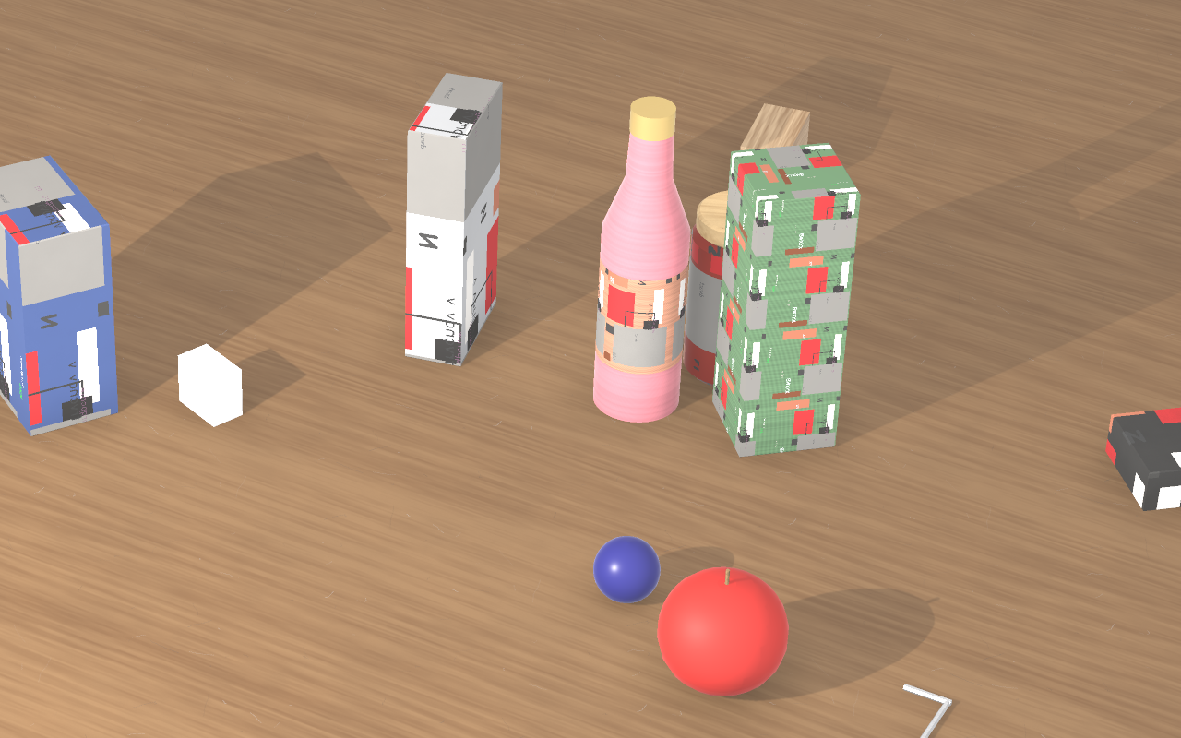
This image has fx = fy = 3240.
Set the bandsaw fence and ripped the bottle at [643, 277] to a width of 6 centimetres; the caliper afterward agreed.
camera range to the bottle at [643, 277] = 221 centimetres
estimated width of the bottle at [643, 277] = 6 centimetres
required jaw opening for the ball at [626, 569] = 4 centimetres
